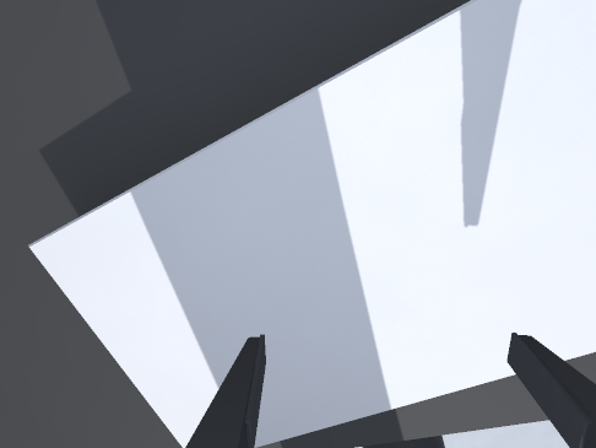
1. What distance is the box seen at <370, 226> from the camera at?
0.131 metres.
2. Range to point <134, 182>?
0.172 metres.
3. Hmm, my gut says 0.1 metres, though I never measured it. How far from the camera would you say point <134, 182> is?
0.172 metres.
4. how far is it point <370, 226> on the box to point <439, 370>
0.062 metres.
